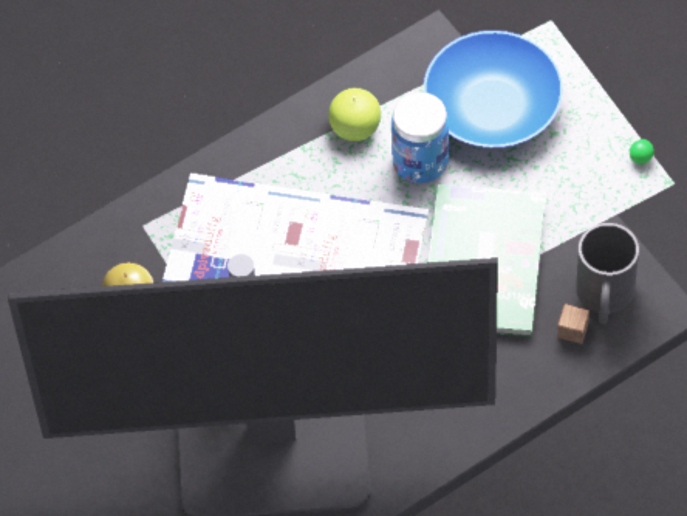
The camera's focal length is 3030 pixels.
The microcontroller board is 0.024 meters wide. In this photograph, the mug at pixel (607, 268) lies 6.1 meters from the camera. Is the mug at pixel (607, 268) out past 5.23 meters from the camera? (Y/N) Y
